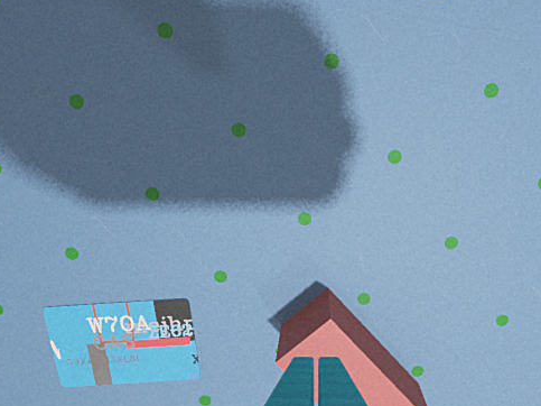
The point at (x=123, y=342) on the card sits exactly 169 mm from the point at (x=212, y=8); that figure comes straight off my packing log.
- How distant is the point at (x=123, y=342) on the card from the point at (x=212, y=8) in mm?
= 169
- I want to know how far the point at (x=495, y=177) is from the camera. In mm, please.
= 178
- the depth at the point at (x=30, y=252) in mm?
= 212
